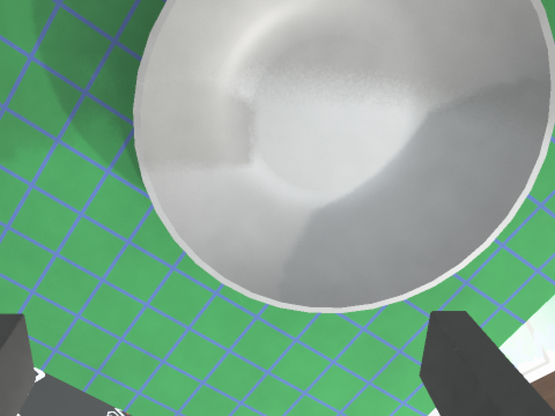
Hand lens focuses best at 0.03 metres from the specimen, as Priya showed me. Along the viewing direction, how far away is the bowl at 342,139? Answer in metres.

about 0.243 metres

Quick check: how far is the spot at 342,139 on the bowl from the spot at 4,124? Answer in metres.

about 0.165 metres

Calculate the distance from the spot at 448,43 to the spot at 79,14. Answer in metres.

about 0.166 metres

